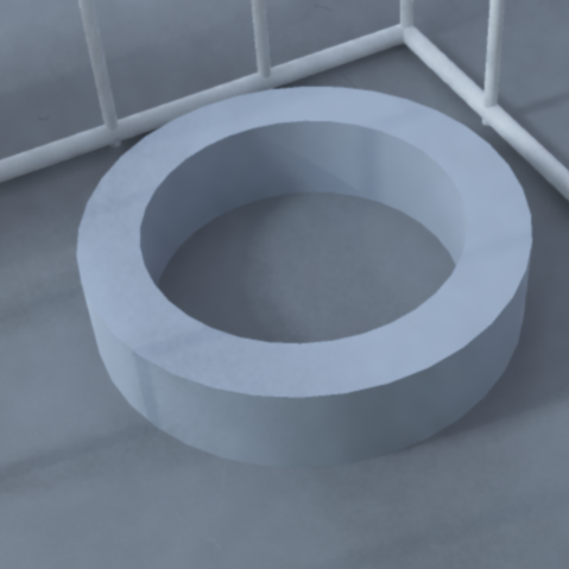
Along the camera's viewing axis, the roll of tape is 0.247m out.
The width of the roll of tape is 0.099m.
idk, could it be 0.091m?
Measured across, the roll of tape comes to 0.099m.
